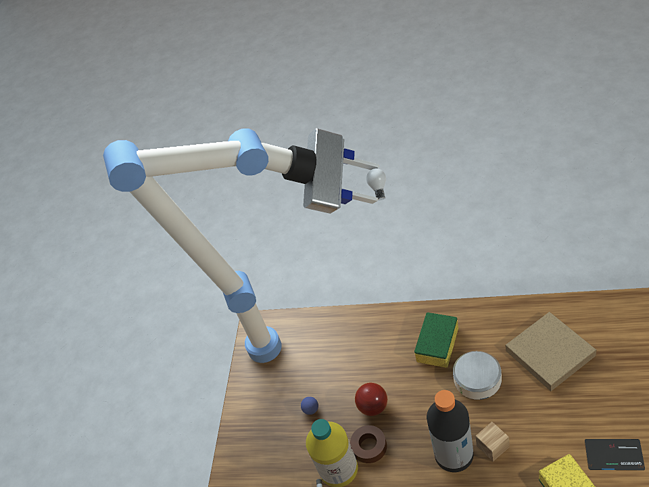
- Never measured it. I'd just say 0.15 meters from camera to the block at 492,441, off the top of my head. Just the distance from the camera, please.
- 1.222 meters
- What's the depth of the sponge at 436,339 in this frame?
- 1.375 meters
